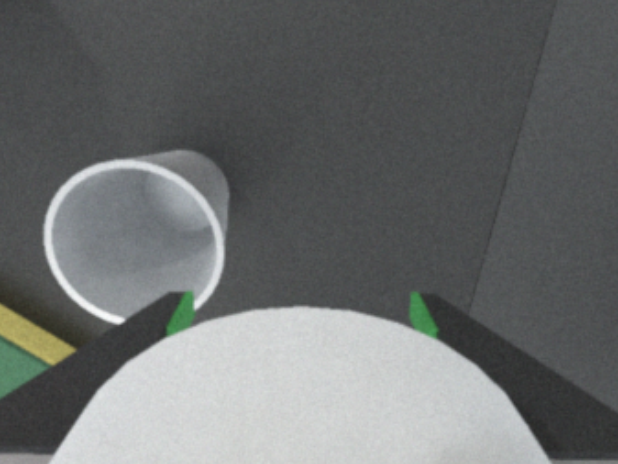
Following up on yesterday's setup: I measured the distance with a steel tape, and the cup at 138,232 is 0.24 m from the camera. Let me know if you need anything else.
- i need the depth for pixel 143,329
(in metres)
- 0.112 m
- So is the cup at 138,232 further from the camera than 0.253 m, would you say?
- no
